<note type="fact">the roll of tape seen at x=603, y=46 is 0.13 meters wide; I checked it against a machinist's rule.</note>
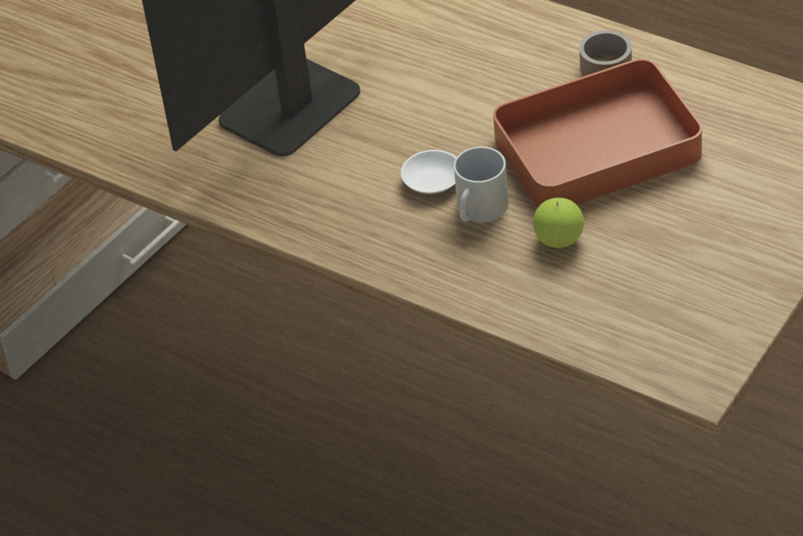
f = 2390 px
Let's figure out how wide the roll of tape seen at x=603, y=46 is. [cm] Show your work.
True span ~ 13.0 cm (as stated)
So the width is 13.0 cm.
